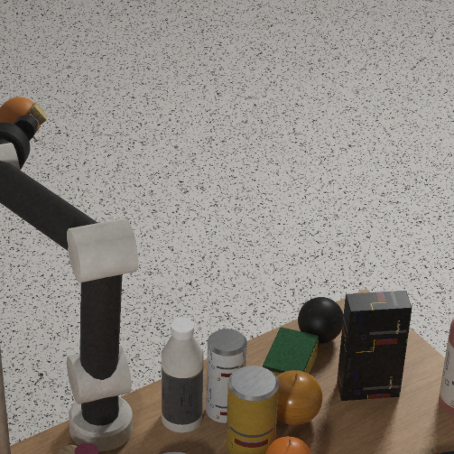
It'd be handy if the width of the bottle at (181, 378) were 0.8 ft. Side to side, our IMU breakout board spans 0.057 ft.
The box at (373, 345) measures 0.3 ft across.
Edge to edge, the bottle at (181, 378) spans 0.2 ft.
